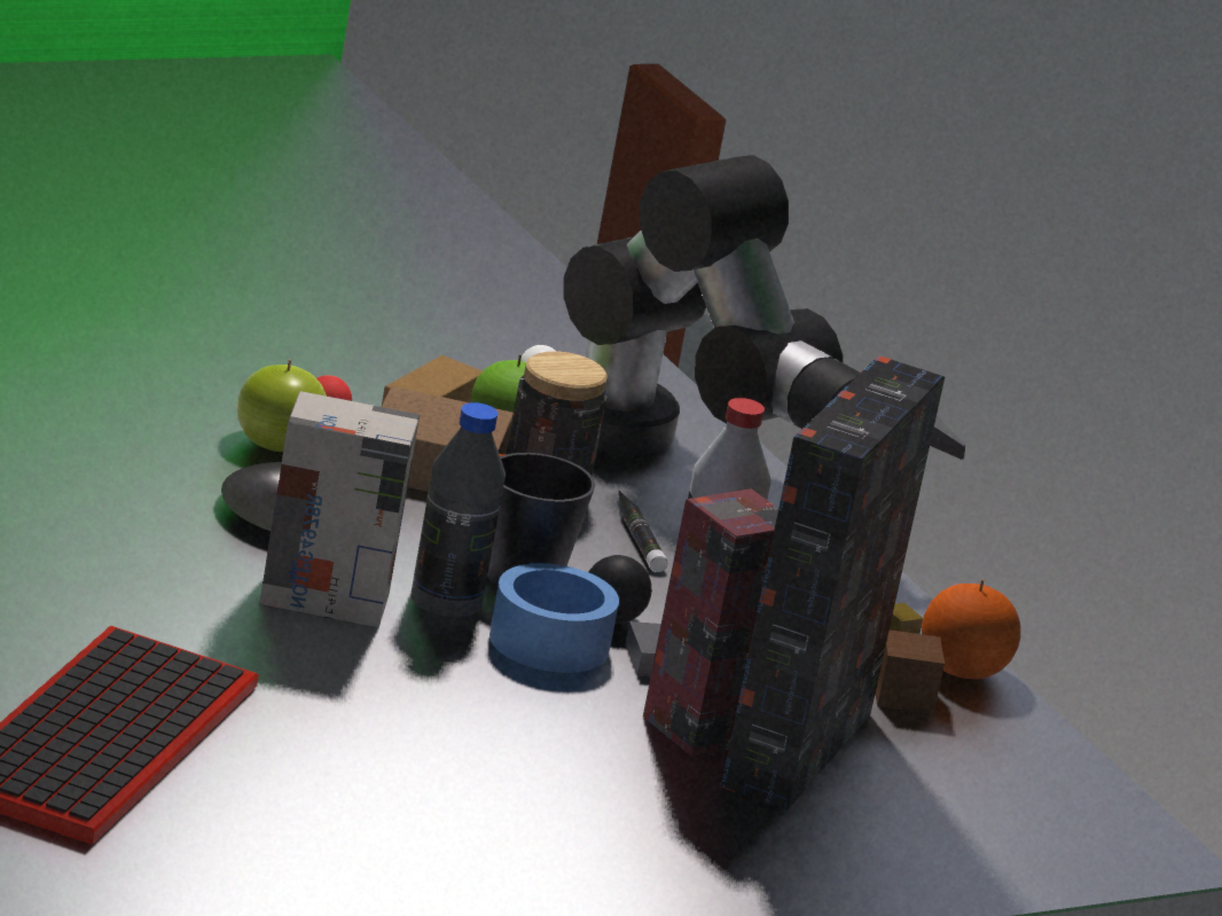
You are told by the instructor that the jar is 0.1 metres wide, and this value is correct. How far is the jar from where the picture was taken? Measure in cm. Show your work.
Real size = 10.0 cm (your figure)
Endpoints: (516, 402), (601, 418)
Size in pixels = √((601 − 516)² + (418 − 402)²) = 86 px
Focal length ≈ 4910 px
Distance from the camera = focal length × real size / size in pixels = 4910 × 10.0 / 86 = 570.9 cm
